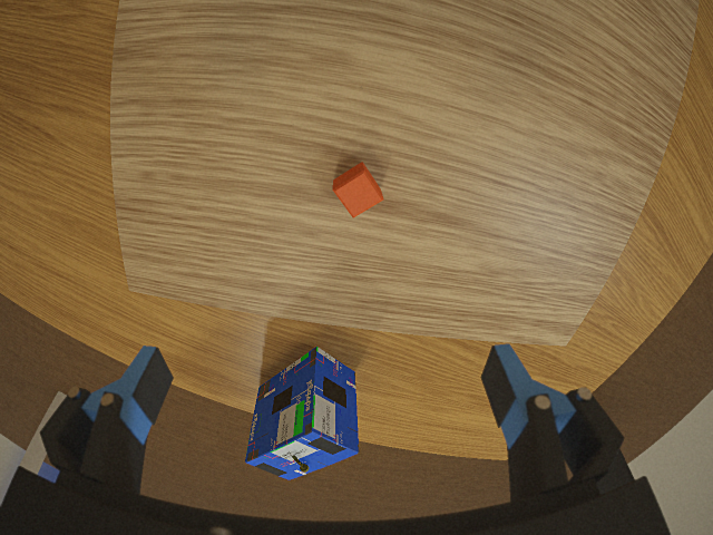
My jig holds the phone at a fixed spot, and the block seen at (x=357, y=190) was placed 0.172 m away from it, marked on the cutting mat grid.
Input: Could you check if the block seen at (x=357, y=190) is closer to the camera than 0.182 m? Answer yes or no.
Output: Yes.
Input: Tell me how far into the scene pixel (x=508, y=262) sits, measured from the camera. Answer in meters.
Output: 0.223
